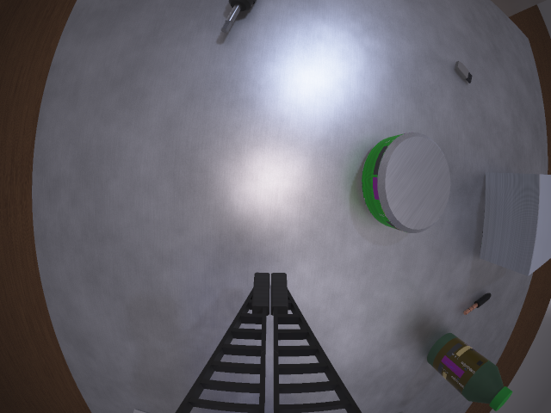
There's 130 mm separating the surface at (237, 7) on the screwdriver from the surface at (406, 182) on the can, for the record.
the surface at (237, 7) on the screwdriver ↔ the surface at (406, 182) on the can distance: 130 mm.
